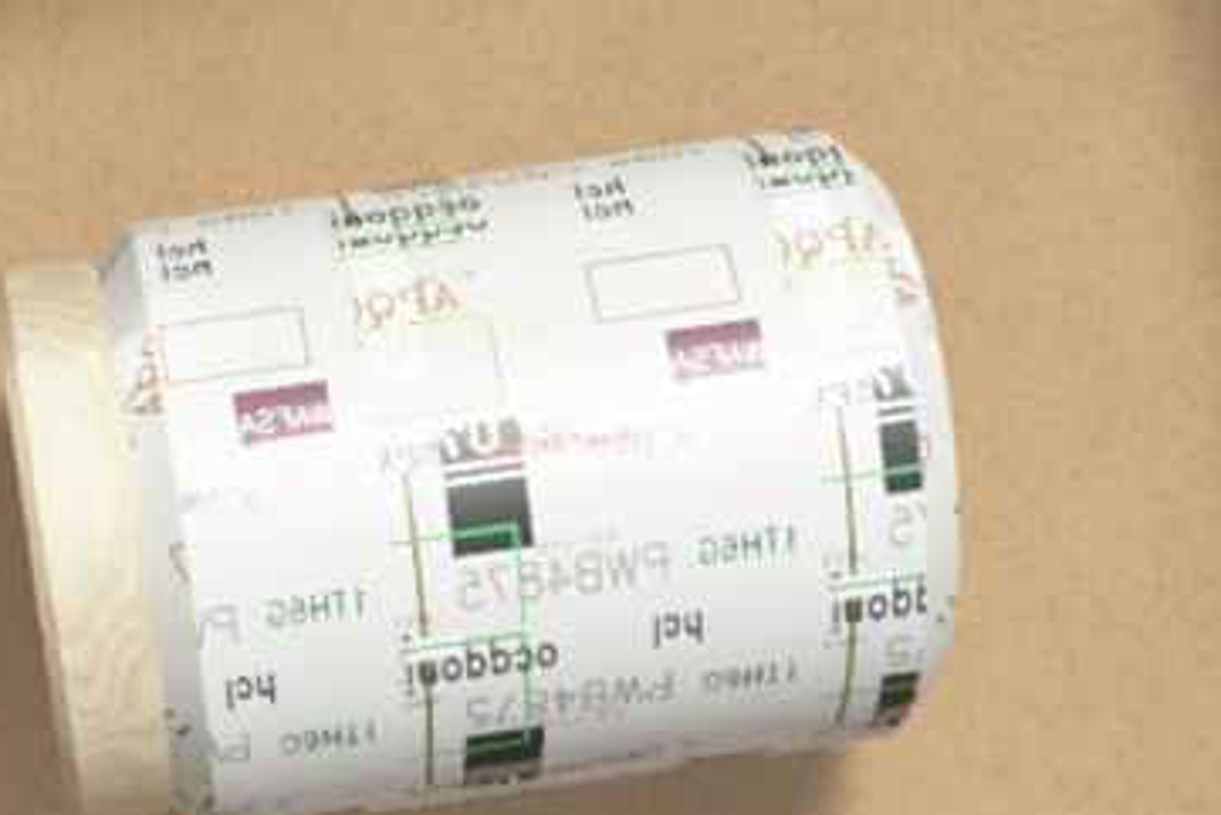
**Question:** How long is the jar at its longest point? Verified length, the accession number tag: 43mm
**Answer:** 121mm

